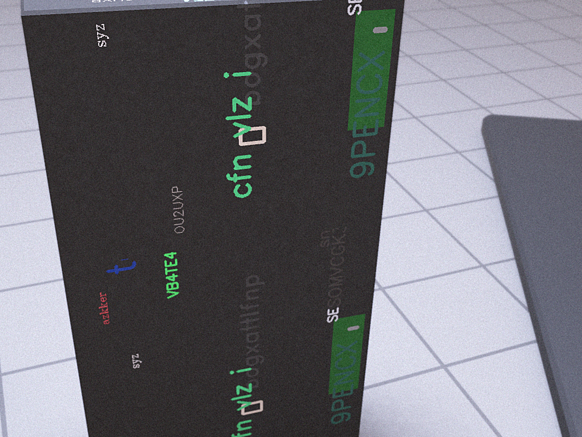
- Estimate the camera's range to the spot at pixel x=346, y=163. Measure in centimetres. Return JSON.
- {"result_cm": 21}
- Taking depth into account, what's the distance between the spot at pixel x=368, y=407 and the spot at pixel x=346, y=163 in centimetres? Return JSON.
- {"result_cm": 13.4}
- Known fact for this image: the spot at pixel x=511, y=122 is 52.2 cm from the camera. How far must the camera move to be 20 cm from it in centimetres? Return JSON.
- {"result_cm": 32.2}
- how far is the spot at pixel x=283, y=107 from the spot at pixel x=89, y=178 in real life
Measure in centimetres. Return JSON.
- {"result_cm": 5.2}
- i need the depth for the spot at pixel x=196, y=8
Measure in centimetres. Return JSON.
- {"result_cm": 17.6}
